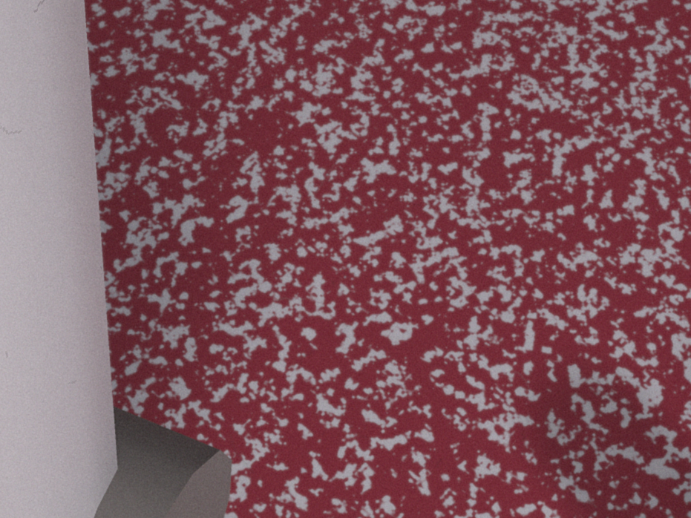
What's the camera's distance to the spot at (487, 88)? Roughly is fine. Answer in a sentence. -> Relative to the camera, the spot at (487, 88) sits at a depth of 62 cm.
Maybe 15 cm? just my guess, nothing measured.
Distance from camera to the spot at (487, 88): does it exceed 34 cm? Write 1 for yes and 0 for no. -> 1
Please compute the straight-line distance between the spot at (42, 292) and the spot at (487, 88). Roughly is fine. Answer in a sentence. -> Measured point to point, the spot at (42, 292) and the spot at (487, 88) are 45 cm apart.
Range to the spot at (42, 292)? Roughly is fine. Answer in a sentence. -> The spot at (42, 292) has a depth from the camera of 19 cm.
